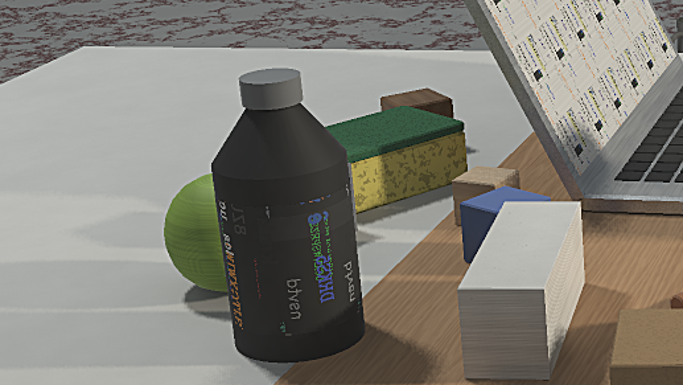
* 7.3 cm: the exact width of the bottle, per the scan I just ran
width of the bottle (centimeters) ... 7.3
